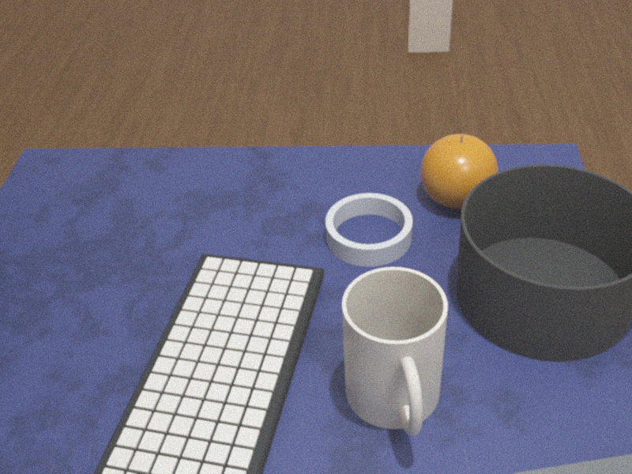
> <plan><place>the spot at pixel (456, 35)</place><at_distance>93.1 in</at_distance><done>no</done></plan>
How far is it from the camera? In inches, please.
About 109 in.
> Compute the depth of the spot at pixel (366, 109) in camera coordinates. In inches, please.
Close to 95.5 in.
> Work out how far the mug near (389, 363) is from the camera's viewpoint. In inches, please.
I'd say 22.6 in.
